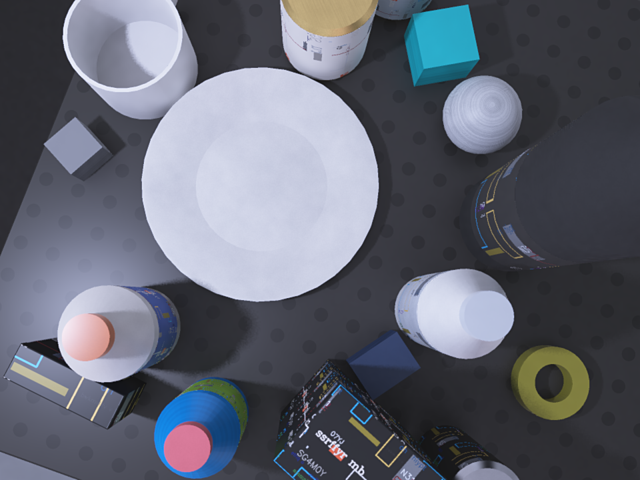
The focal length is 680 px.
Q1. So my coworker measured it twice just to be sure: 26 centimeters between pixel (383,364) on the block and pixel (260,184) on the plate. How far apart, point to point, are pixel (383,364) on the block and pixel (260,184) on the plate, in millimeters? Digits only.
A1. 260

